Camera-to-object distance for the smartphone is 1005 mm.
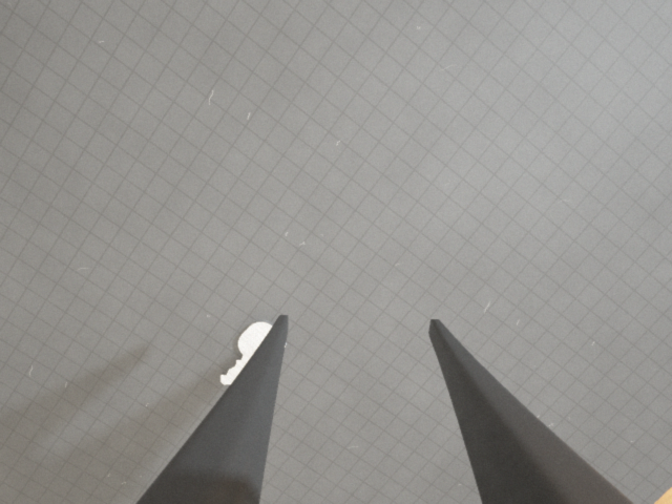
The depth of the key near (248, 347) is 182 mm.
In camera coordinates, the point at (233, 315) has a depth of 183 mm.
